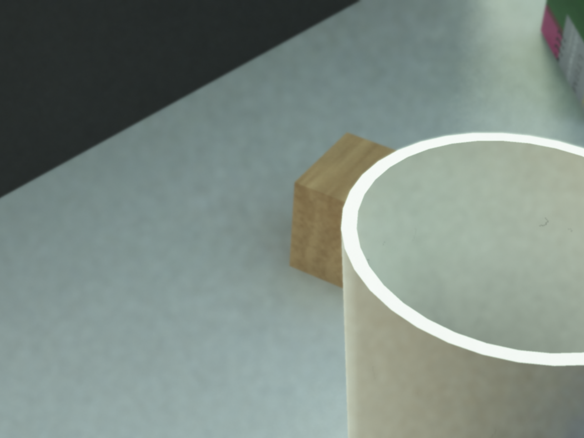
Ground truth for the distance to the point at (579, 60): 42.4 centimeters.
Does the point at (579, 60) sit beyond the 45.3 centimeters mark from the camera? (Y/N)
N
